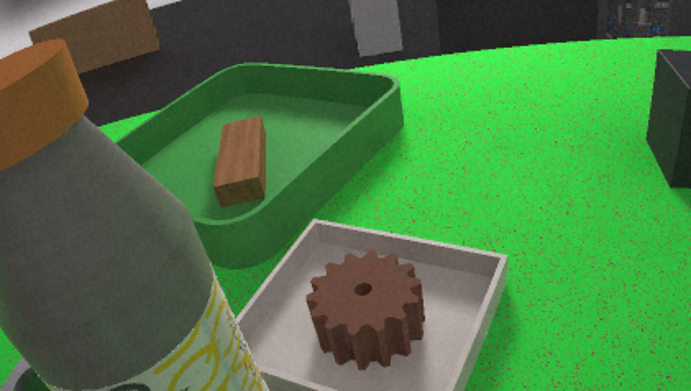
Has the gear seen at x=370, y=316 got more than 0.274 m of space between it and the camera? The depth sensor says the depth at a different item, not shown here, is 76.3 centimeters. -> No
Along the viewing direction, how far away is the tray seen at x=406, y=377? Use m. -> 0.196 m
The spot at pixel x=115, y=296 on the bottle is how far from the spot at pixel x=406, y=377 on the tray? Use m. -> 0.127 m
